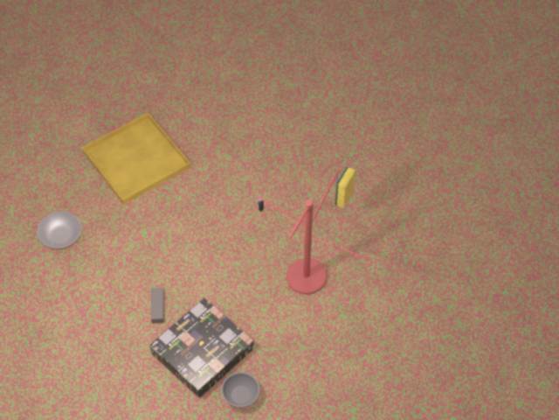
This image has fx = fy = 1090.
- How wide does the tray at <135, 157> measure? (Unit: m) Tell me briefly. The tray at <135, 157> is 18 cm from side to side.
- 0.18 m wide.
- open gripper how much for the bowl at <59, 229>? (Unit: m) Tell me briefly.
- 0.09 m wide.
